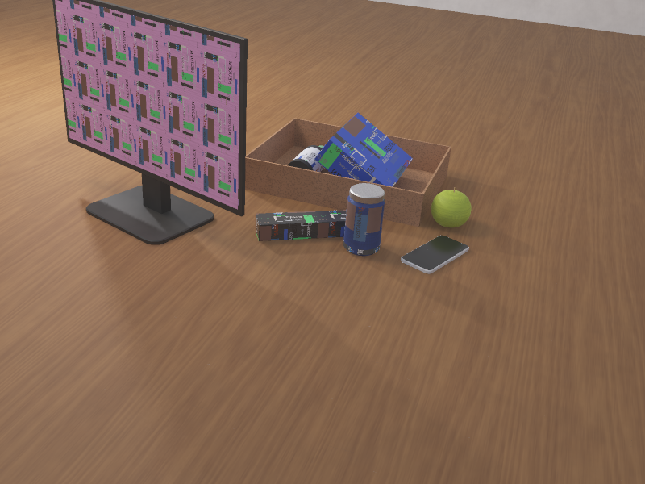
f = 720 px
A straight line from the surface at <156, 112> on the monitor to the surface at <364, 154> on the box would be 17.9 inches long.
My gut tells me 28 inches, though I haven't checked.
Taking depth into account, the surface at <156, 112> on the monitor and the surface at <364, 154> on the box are 17.9 inches apart.
